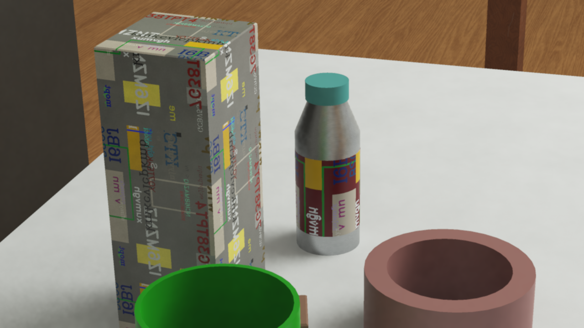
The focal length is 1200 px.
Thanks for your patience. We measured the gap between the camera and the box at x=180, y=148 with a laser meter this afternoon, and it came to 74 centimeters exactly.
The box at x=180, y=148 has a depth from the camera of 74 centimeters.
